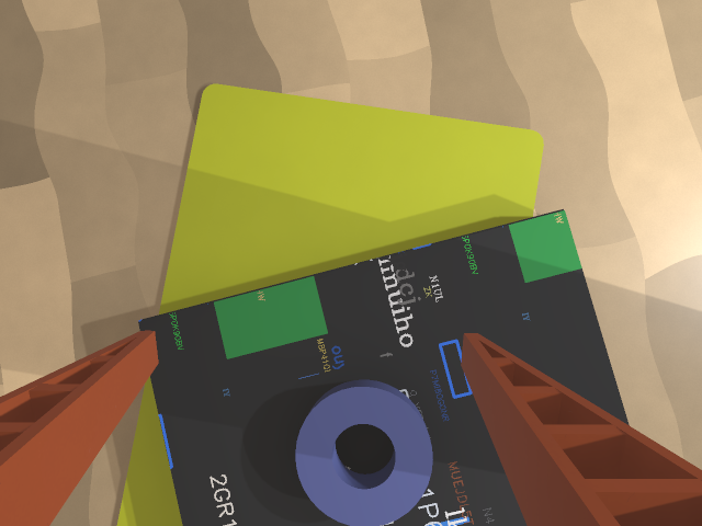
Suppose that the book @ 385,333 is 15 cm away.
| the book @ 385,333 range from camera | 15 cm |
